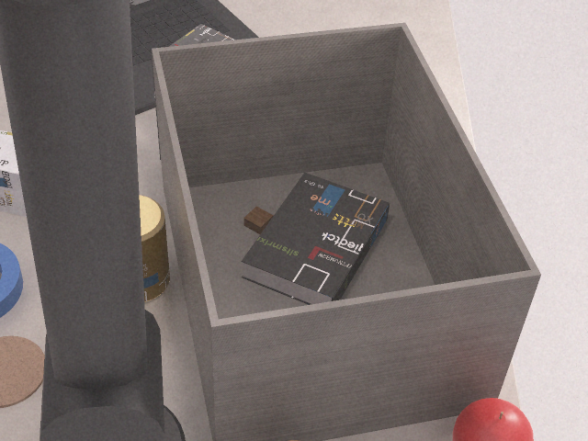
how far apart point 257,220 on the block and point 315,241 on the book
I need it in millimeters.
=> 86
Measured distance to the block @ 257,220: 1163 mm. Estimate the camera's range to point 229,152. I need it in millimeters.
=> 1189
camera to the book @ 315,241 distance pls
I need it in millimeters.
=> 1121
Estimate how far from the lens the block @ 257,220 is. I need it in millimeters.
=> 1163
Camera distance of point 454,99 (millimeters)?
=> 1370
